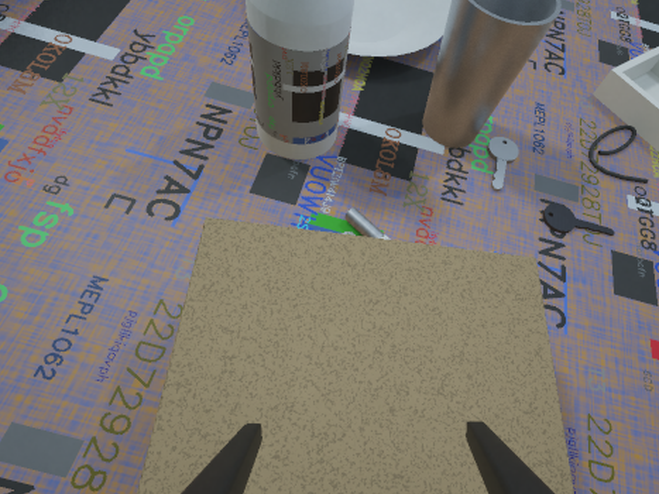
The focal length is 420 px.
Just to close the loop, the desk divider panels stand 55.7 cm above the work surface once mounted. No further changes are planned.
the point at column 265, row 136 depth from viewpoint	31.5 cm
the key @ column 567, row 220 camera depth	31 cm
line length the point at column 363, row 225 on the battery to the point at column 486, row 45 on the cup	13.1 cm
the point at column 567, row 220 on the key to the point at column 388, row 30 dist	23.9 cm
